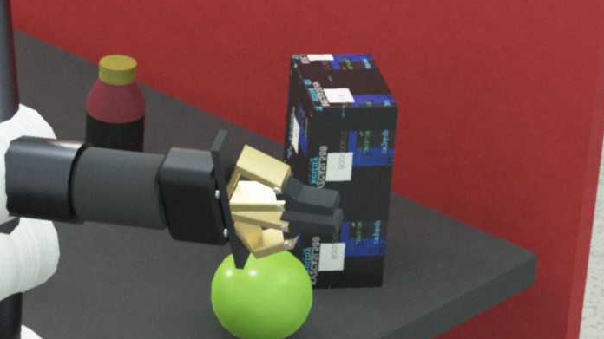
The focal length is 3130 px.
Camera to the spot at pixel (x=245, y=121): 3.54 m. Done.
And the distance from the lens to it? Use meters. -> 3.54 m
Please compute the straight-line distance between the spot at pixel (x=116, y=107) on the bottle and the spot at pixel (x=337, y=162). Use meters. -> 0.3 m
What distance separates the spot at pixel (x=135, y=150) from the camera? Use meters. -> 3.29 m
